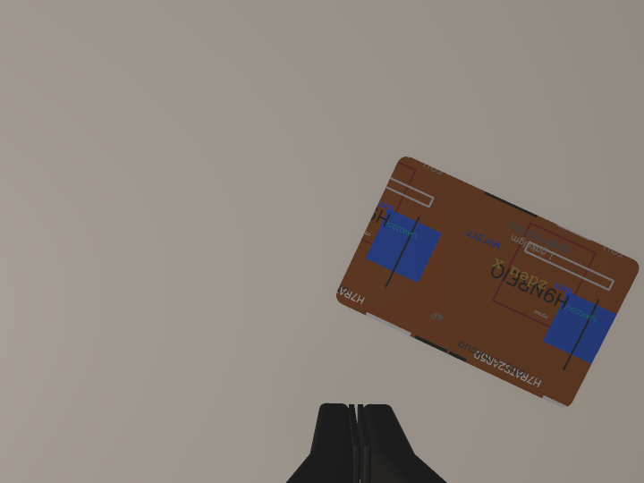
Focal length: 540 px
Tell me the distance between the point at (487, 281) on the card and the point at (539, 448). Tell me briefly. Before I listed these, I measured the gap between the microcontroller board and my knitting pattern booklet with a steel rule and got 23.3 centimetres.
About 5.9 centimetres apart.

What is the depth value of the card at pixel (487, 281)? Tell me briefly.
About 17.9 centimetres from the camera.

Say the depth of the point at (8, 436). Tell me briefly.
I'd say 19.2 centimetres.

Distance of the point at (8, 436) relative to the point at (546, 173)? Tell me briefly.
It's about 20.7 centimetres.

